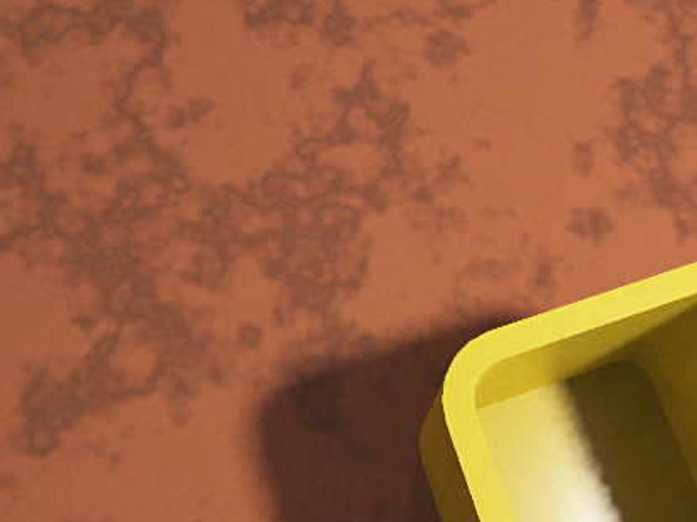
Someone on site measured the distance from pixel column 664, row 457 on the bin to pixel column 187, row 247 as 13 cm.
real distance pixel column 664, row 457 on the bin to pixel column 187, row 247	13 cm
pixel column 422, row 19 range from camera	25.9 cm
